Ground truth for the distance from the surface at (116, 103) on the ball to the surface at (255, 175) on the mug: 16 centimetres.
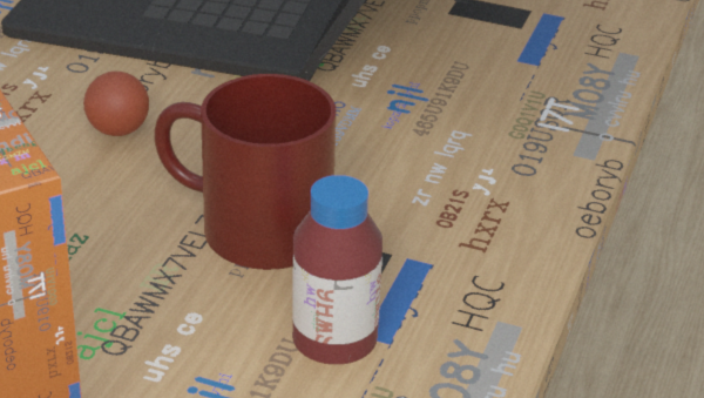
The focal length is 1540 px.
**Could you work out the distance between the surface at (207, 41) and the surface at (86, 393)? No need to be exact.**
35 centimetres

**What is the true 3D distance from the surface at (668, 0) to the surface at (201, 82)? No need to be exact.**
37 centimetres

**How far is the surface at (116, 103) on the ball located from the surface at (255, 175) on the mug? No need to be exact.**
16 centimetres

